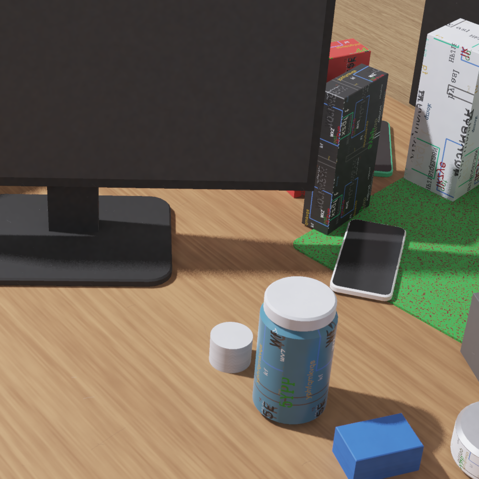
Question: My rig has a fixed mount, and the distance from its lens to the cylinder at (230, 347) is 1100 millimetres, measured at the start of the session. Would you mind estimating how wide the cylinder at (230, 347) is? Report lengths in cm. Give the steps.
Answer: Depth = 110.0 cm (your figure)
Edges: (210, 346), (251, 348)
Apparent size = sqrt((251 - 210)^2 + (348 - 346)^2) = 41 px
Focal length: about 1120 px
True size = depth * apparent size / focal length = 110.0 * 41 / 1120 = 4.0 cm
